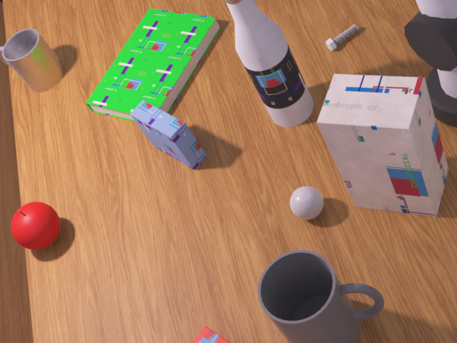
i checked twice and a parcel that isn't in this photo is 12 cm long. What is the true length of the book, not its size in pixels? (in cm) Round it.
20
